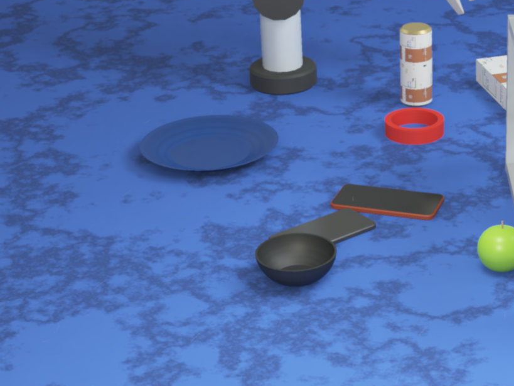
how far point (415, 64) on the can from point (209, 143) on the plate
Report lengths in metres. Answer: about 0.37 m
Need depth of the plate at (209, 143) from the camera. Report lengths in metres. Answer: about 2.31 m
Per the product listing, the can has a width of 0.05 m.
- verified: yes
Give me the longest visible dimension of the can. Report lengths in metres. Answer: about 0.14 m
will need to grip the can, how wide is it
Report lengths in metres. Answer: 0.05 m
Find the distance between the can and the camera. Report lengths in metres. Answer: about 2.34 m
